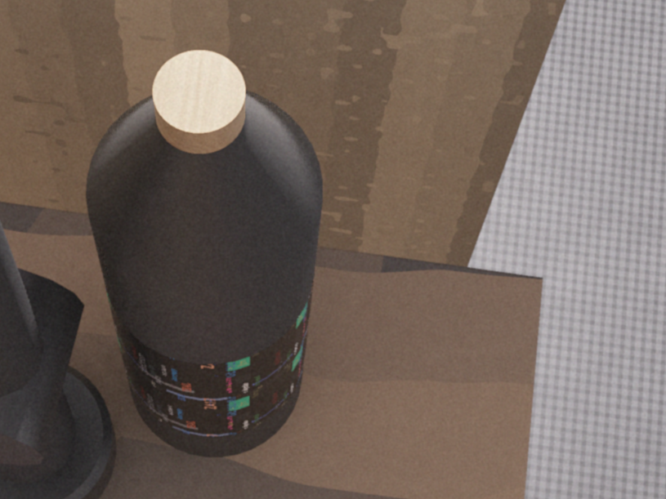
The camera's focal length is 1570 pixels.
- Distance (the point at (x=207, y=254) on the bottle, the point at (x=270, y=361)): 0.121 m.
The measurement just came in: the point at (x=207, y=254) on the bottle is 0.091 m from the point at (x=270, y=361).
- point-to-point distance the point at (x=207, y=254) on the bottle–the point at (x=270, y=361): 0.091 m.
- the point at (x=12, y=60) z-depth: 0.862 m.
